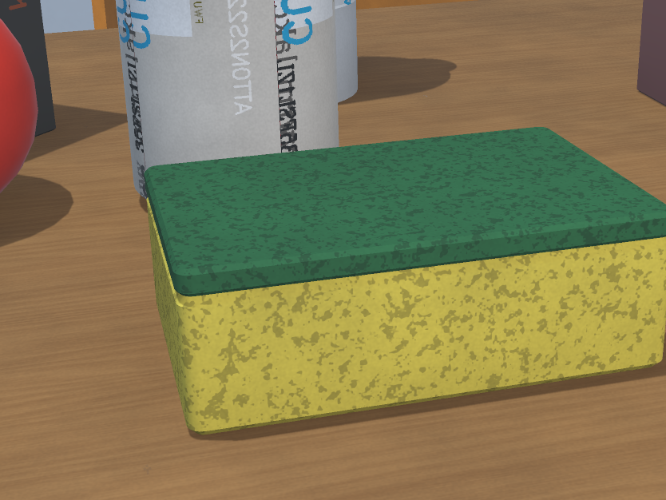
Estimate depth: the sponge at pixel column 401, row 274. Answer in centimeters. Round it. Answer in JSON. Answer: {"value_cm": 24}
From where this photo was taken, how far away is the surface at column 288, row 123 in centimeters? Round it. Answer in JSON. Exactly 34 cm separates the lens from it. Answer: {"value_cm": 34}
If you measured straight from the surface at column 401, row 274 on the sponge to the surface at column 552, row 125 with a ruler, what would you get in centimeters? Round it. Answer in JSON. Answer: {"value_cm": 23}
